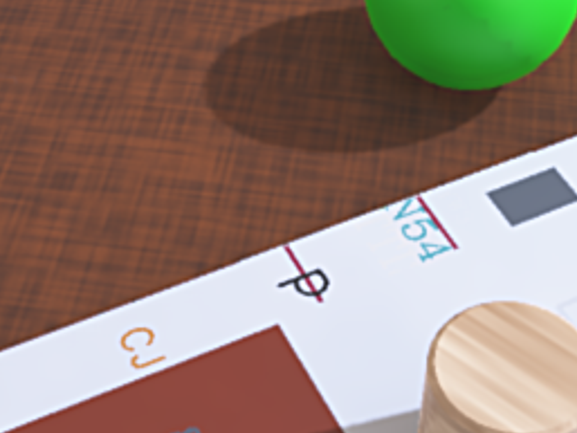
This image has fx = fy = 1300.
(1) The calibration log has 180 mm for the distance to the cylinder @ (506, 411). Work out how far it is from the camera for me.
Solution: 180 mm from the camera.
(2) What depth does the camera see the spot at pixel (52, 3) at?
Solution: The depth is 294 mm.
